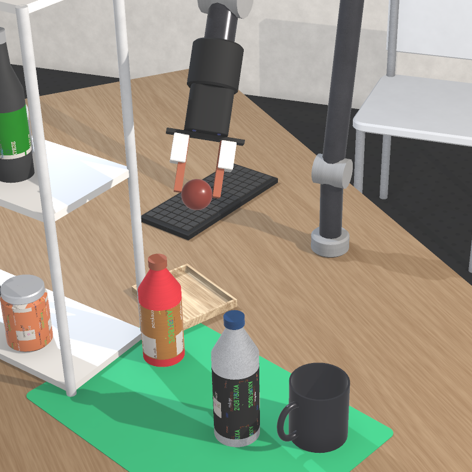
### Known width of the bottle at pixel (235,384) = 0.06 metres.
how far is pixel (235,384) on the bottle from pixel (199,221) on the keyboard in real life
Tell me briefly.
Straight line: 0.59 metres.

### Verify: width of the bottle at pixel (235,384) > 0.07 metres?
Nope.

